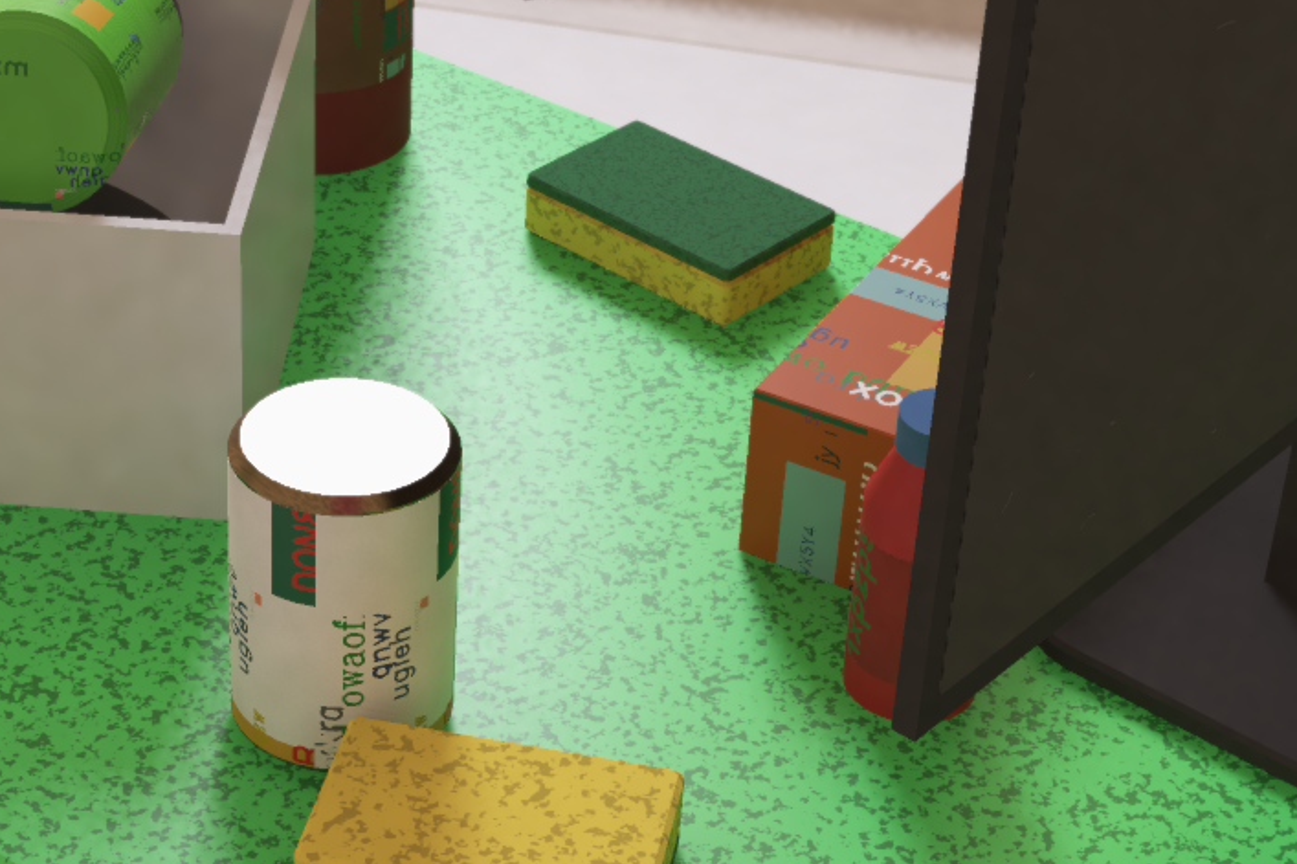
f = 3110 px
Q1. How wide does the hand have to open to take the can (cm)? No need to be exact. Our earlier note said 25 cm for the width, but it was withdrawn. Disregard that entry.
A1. 7 cm

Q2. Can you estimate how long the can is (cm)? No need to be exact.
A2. 11 cm

